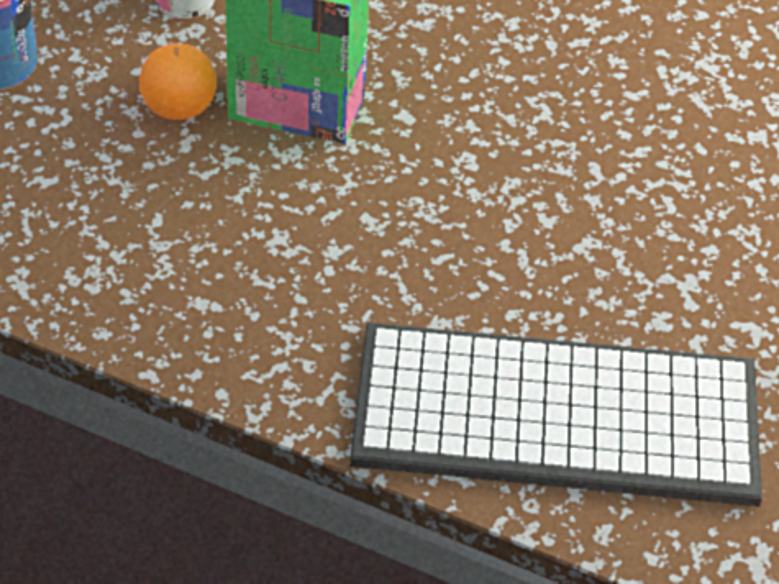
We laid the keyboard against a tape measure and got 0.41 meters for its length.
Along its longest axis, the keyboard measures 0.41 meters.
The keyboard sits 2.14 meters from the camera.
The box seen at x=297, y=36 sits 2.35 meters from the camera.
